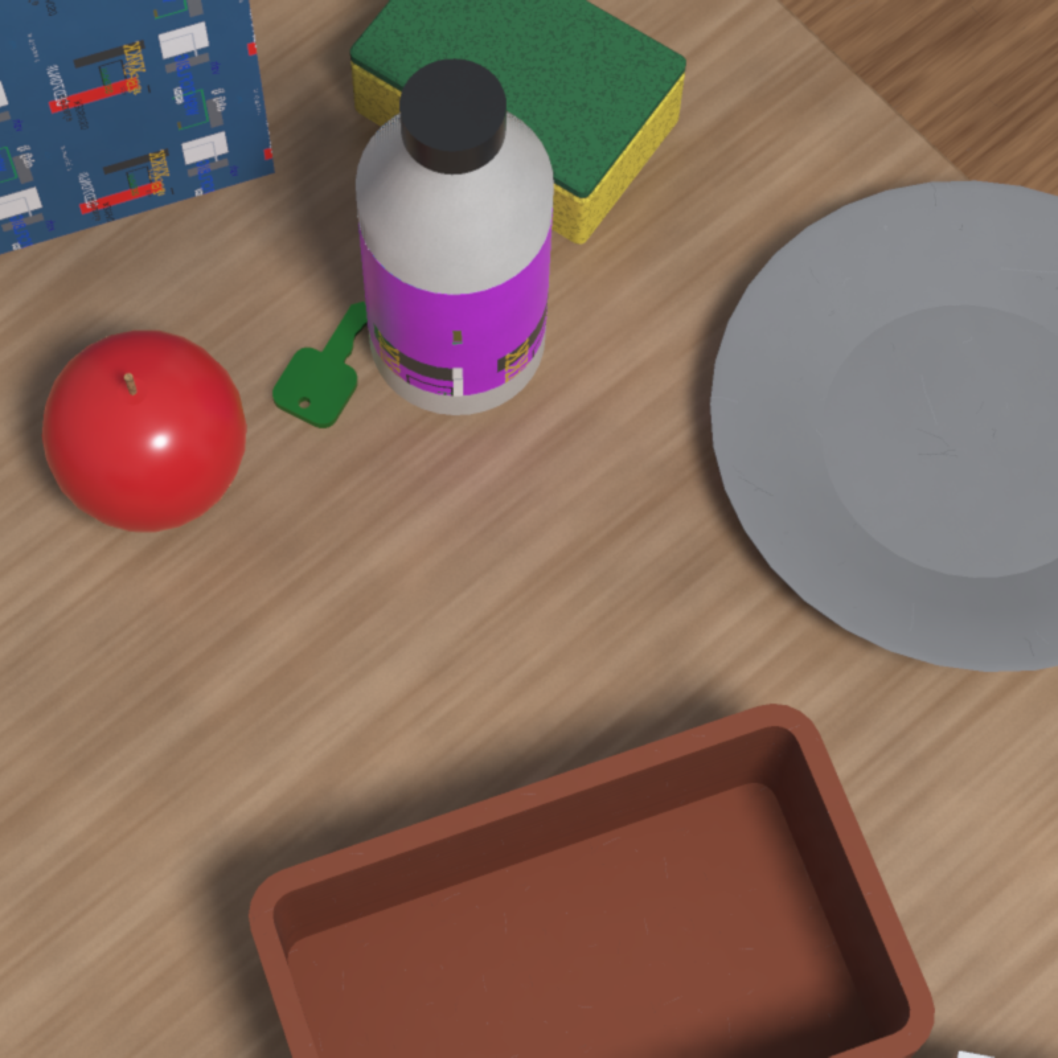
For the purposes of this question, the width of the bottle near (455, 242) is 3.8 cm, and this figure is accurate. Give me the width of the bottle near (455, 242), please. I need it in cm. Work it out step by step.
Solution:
Actual size ≈ 3.8 cm (given)
Answer: 3.8 cm
